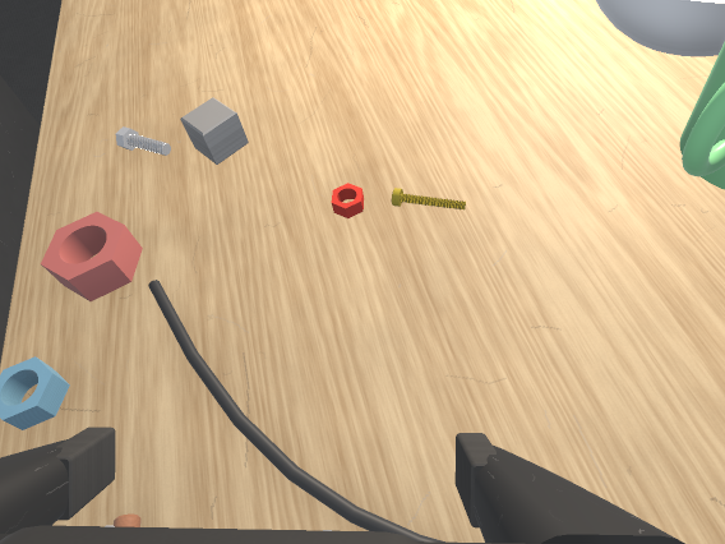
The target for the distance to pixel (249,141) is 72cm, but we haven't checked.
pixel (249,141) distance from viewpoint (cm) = 32.7
